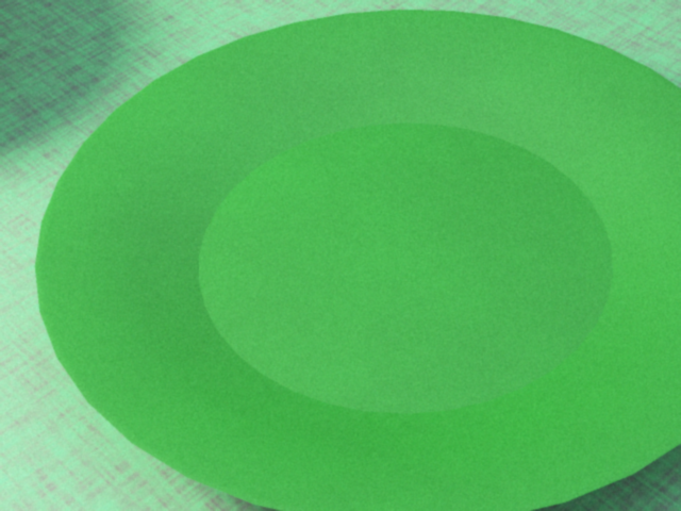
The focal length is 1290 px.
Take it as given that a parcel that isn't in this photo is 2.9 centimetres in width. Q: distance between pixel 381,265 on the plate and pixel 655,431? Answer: 12.5 centimetres
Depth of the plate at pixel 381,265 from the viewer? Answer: The plate at pixel 381,265 sits about 47.4 centimetres away.
